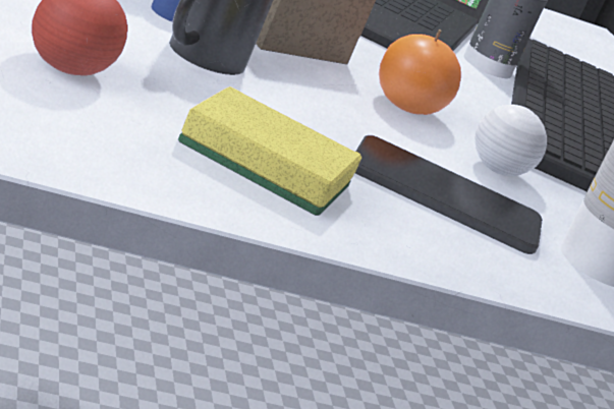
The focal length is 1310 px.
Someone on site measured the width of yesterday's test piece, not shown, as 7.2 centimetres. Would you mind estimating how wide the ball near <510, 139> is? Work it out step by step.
Depth ~ 103.1 cm
Edges: (475, 140), (546, 140)
Size in the image = 546 - 475 = 71 px
Physical size = depth * size in the image / focal length = 103.1 * 71 / 1310 = 5.6 cm
